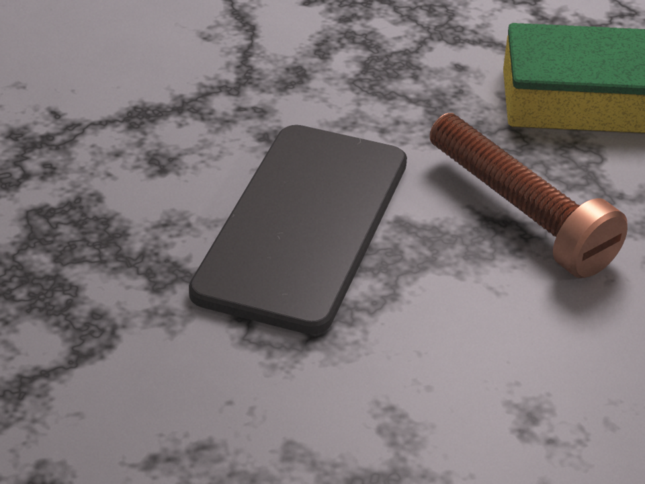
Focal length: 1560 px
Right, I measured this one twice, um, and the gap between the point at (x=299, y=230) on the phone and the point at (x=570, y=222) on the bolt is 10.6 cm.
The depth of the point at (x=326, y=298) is 58.7 cm.
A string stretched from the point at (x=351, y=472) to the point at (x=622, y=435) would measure 9.8 cm.
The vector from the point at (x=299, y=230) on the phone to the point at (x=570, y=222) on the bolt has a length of 10.6 cm.
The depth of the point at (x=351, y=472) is 53.1 cm.
